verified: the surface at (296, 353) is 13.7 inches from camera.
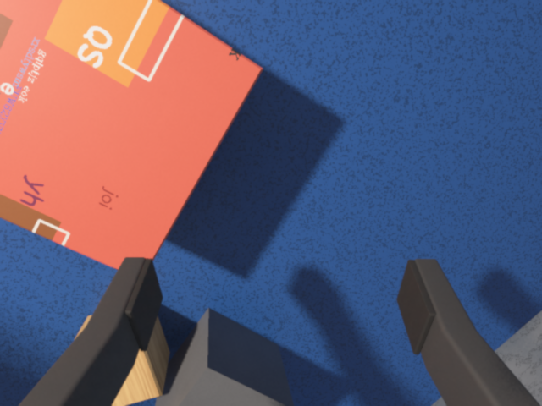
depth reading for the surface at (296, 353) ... 13.7 inches.
